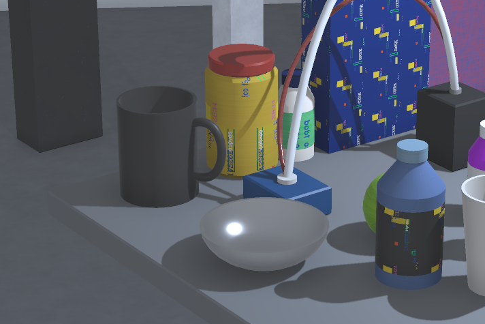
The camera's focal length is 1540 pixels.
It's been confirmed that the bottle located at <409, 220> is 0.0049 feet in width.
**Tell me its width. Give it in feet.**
I think there's been a mix-up: it looks like 0.2 feet, not 0.0049 feet.

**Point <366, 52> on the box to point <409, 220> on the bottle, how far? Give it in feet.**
1.2 feet

